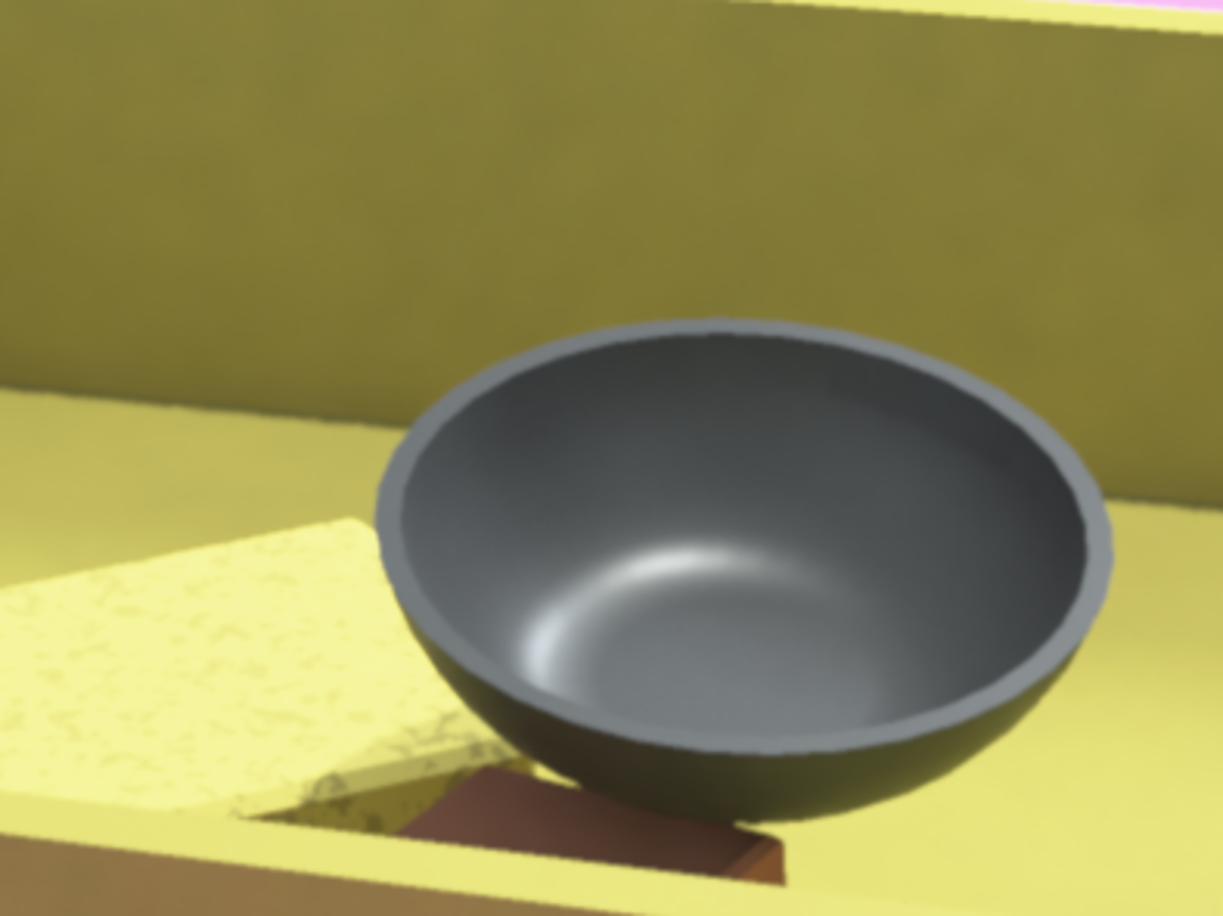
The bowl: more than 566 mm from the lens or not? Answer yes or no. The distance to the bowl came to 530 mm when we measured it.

No

